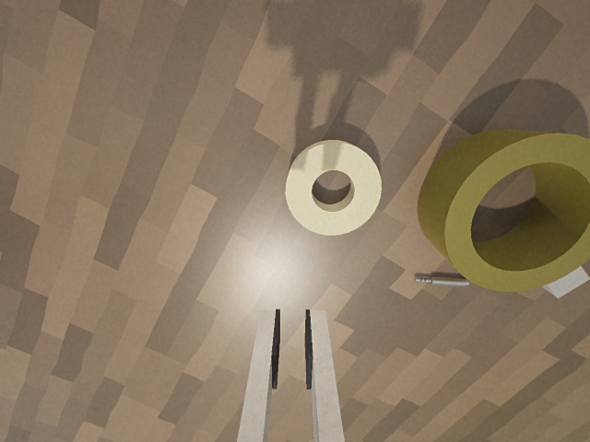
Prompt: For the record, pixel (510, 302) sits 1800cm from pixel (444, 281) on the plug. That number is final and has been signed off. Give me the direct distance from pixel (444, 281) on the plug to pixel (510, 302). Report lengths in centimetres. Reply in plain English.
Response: 1800cm can't be right. It looks like about 7.4cm.

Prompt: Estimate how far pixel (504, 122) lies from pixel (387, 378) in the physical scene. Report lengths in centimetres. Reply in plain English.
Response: It's about 26.4cm.

